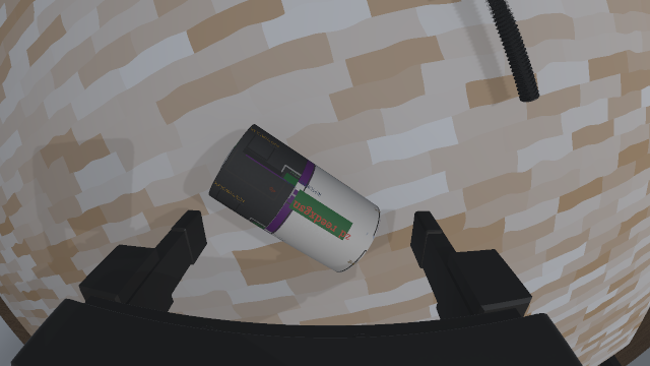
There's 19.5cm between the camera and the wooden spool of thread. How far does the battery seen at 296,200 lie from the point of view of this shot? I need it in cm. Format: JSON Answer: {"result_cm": 10.3}
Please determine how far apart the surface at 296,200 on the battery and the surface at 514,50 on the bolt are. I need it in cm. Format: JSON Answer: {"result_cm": 10.3}
